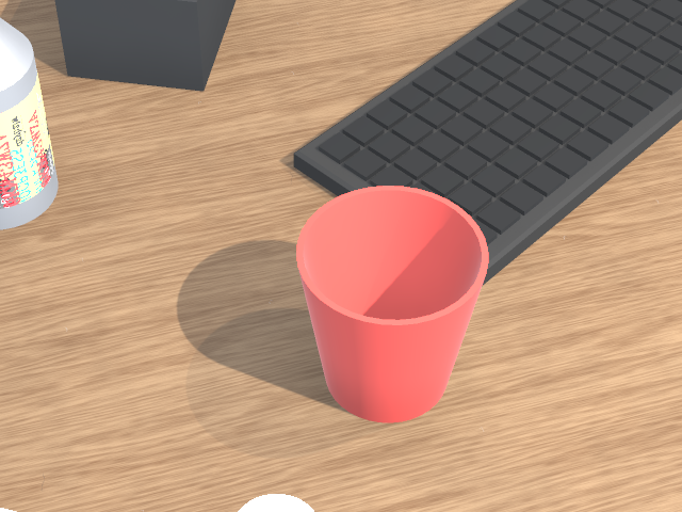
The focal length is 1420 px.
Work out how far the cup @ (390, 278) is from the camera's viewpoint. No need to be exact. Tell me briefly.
The camera is separated from the cup @ (390, 278) by 67 cm.
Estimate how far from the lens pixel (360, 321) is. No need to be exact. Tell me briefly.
Pixel (360, 321) sits 59 cm from the camera.
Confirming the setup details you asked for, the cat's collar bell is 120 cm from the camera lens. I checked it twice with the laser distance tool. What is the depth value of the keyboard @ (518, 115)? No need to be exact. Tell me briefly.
The camera is separated from the keyboard @ (518, 115) by 78 cm.
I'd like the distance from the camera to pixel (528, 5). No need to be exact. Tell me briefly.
Pixel (528, 5) is at a depth of 85 cm.
